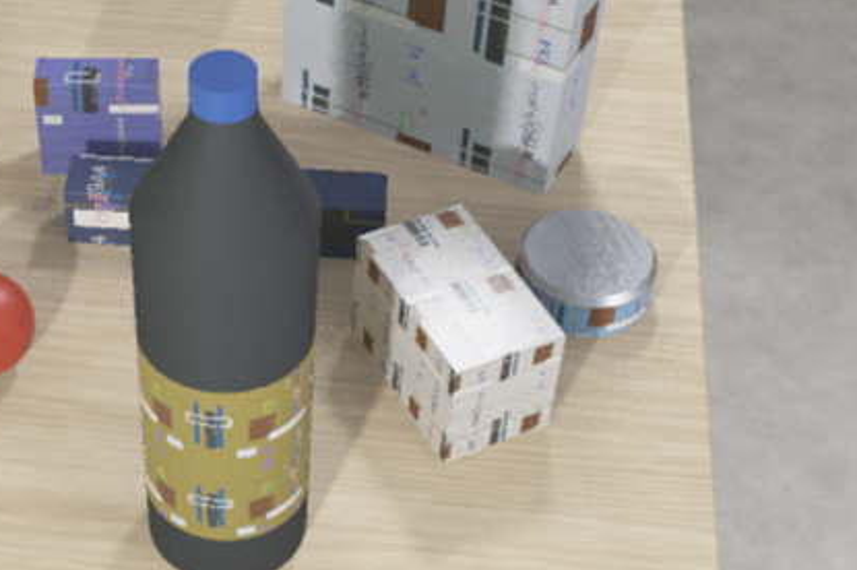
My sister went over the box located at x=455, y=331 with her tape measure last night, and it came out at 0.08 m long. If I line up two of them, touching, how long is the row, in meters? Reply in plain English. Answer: That comes to 0.16 m.
